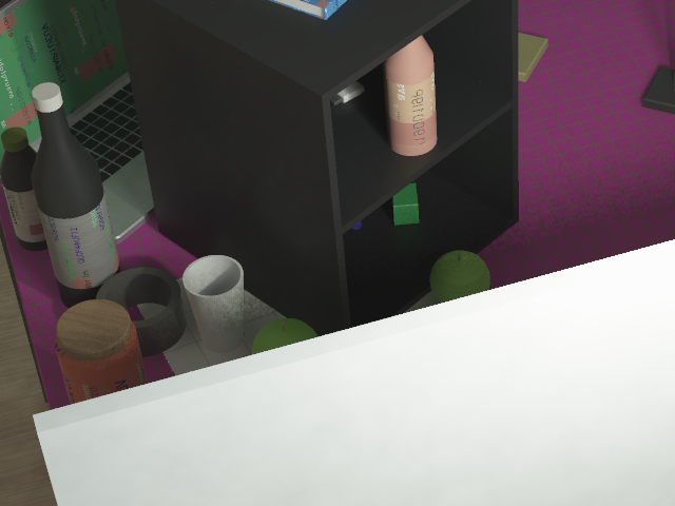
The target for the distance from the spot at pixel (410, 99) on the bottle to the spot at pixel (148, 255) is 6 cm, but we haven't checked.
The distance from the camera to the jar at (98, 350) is 186 cm.
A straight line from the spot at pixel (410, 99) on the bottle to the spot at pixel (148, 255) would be 43 cm long.
